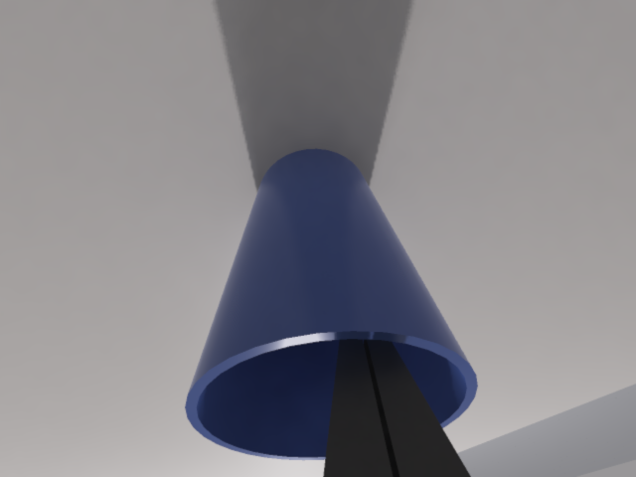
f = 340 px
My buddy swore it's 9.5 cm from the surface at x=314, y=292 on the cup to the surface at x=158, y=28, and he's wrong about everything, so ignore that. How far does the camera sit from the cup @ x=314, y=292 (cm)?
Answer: 8.3
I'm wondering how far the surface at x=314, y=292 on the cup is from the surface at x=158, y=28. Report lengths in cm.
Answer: 12
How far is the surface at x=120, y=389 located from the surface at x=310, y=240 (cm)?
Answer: 30.1
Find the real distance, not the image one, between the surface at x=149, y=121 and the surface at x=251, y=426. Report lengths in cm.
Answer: 13.4
